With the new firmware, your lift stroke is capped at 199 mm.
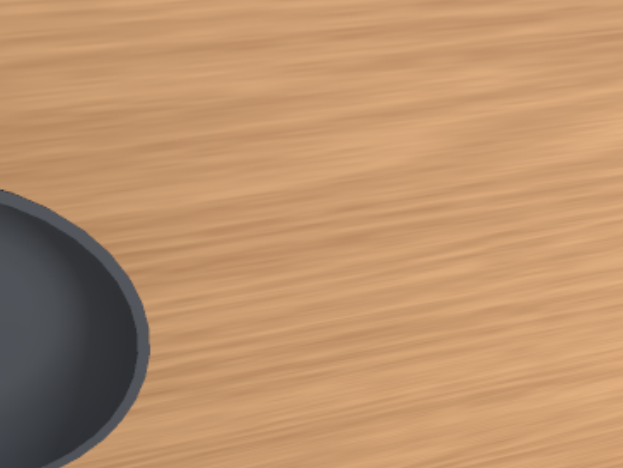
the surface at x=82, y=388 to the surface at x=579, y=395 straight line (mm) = 182
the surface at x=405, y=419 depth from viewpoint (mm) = 266
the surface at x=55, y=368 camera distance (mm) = 212
